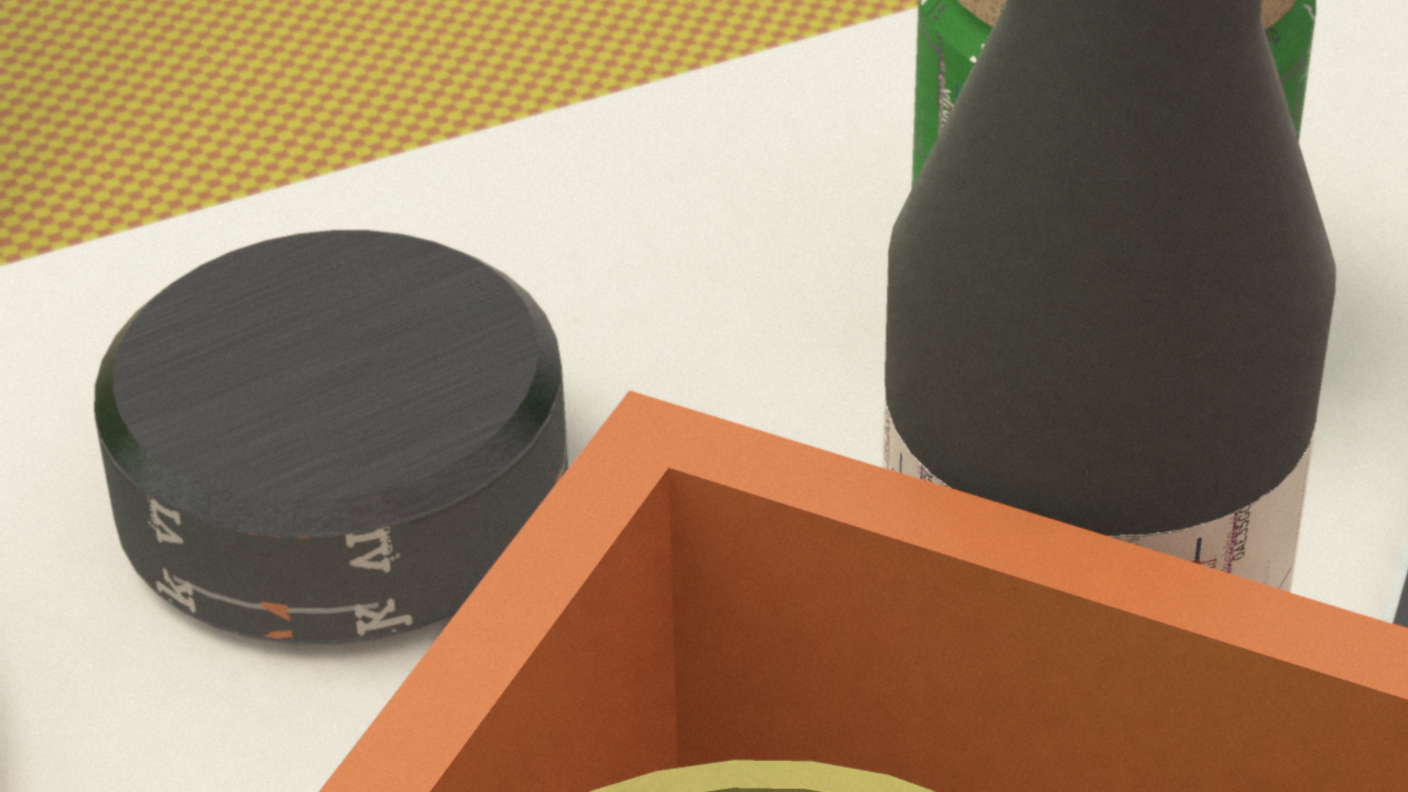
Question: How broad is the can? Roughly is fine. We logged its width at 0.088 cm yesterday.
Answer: About 8 cm, going by the photo. Is 0.088 cm a typo?

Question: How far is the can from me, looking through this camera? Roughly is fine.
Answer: About 54 cm.

